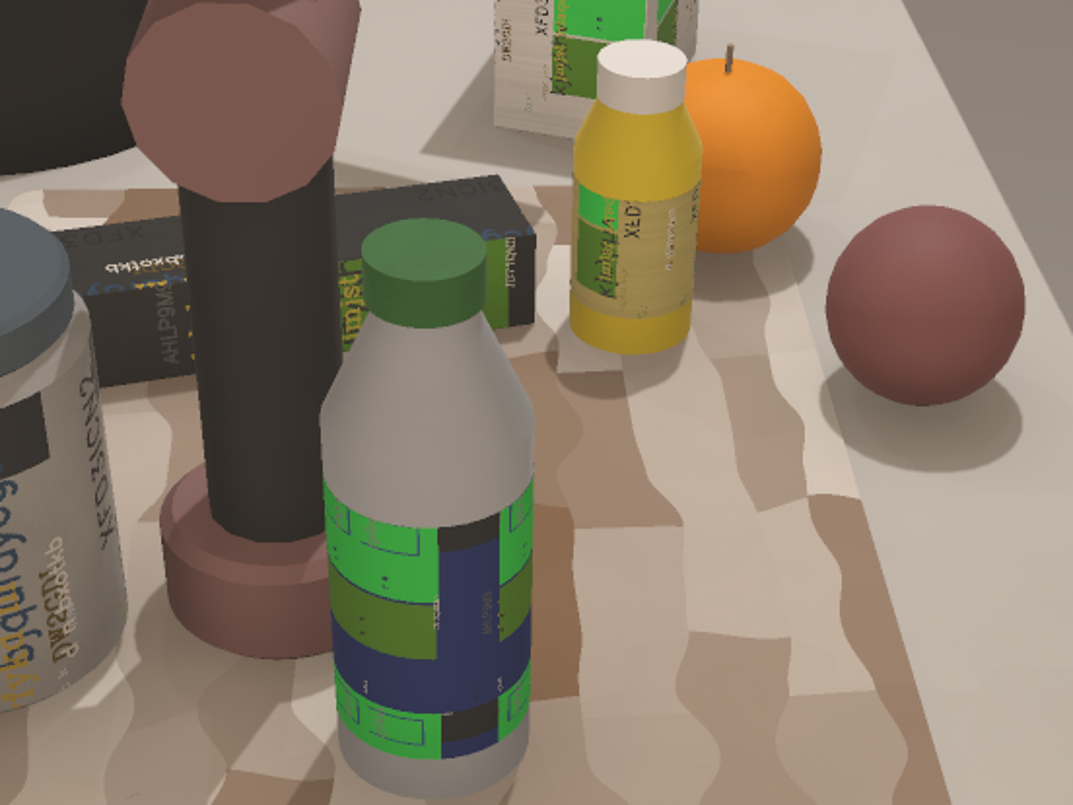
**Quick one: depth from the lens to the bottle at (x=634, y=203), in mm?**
745 mm

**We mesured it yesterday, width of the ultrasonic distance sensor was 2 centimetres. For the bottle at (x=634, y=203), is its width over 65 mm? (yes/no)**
No

